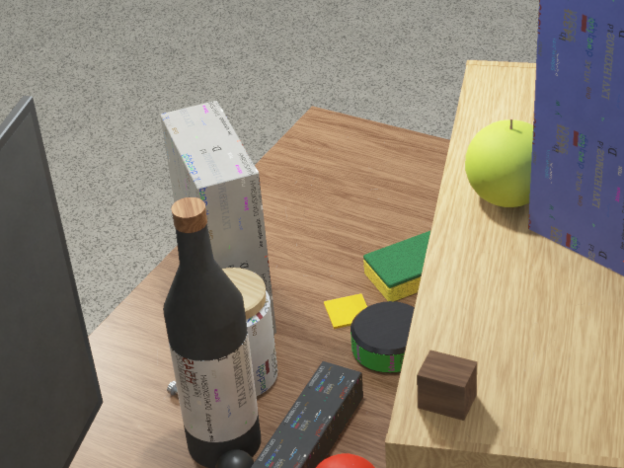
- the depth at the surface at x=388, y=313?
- ~1424 millimeters
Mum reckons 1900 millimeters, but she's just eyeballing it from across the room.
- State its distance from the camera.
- ~1424 millimeters
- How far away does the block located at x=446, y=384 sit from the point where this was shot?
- ~889 millimeters
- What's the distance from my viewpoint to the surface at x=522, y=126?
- ~1063 millimeters
